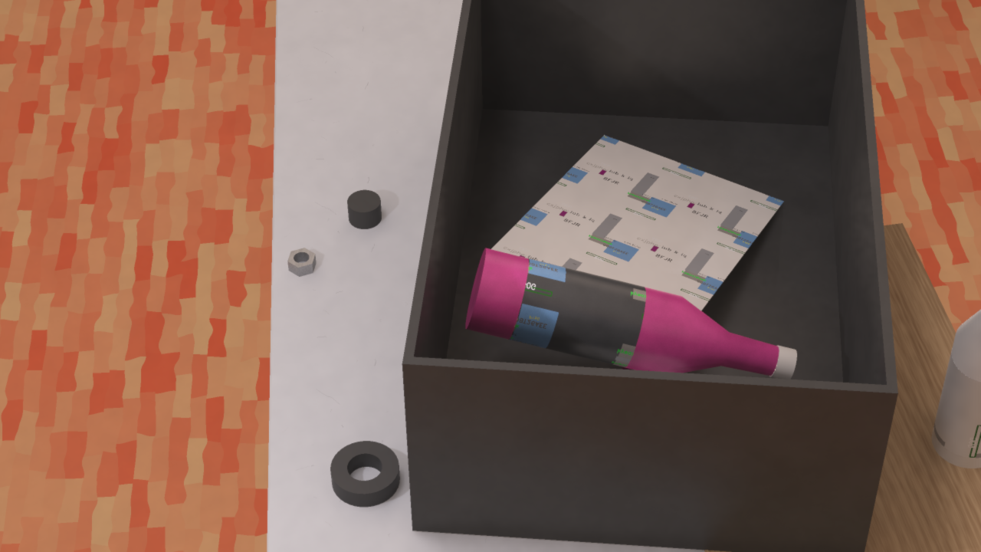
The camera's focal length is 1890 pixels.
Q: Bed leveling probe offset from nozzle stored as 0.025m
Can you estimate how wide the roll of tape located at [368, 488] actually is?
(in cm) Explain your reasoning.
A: Distance ≈ 171.9 cm
Opposite edges: (331, 476), (399, 471)
Size in pixels = √((399 - 331)² + (476 - 471)²) = 68 px
Real size = distance × size in pixels / focal length = 171.9 × 68 / 1890 = 6.2 cm
